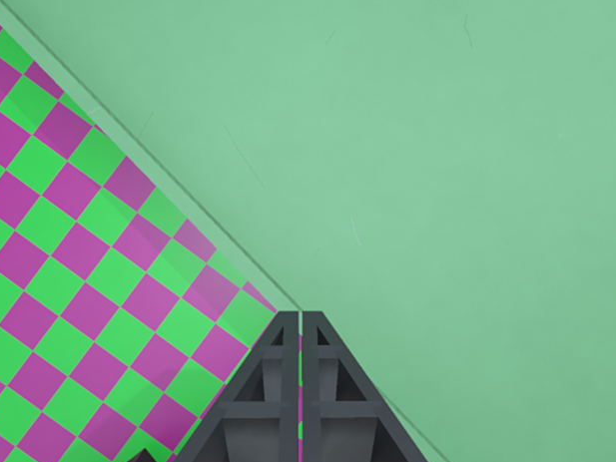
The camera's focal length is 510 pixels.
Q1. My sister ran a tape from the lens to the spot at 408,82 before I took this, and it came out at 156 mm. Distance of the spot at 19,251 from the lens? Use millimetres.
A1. 156 millimeters

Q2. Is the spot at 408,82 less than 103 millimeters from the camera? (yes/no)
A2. No

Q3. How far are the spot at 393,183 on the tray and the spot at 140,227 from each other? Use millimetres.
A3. 79 millimeters

